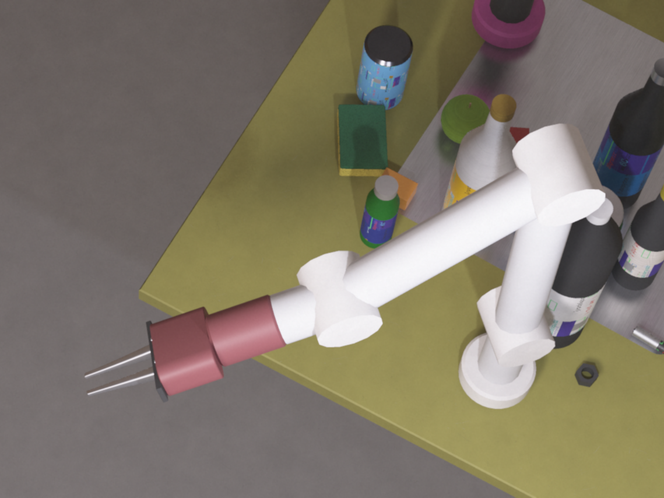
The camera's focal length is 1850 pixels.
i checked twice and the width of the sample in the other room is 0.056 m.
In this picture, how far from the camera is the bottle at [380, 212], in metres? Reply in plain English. It's about 2.38 m away.
